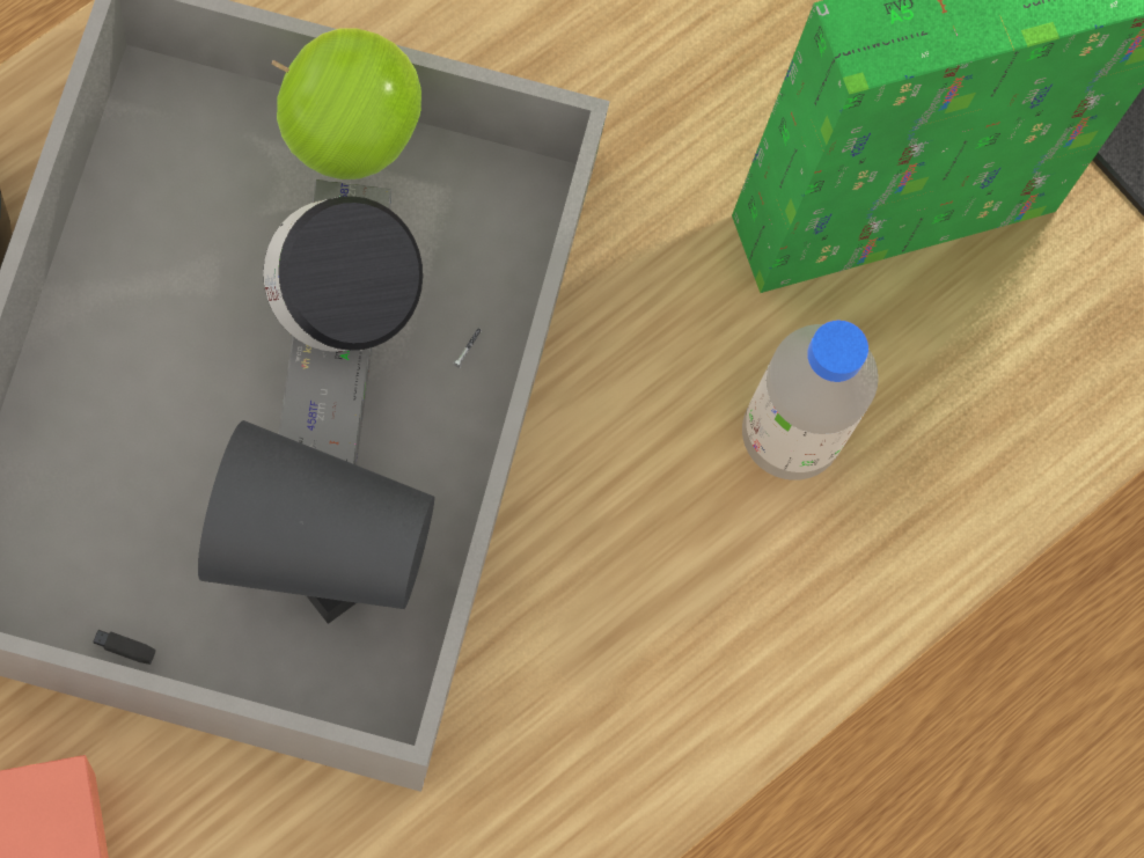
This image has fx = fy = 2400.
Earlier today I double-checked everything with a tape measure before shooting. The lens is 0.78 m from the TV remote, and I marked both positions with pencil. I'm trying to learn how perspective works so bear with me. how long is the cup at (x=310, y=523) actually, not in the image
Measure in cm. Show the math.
Depth ≈ 125.5 cm
Edges: (210, 497), (423, 550)
Size in the image = √((423 - 210)² + (550 - 497)²) = 219 px
Real size = depth · size in the image / focal length = 125.5 · 219 / 2400 = 11.5 cm
